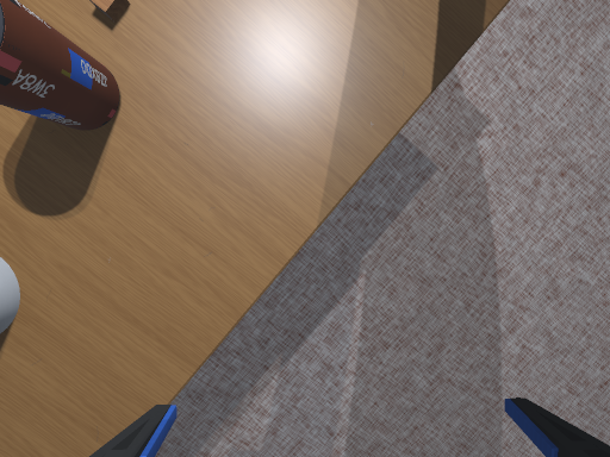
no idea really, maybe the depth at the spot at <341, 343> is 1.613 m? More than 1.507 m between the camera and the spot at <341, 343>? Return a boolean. false
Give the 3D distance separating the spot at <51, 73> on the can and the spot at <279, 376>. The distance from the spot at <51, 73> on the can to the spot at <279, 376> is 1.093 m.
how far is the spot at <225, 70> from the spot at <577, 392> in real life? The direct distance between the spot at <577, 392> and the spot at <225, 70> works out to 1.459 m.
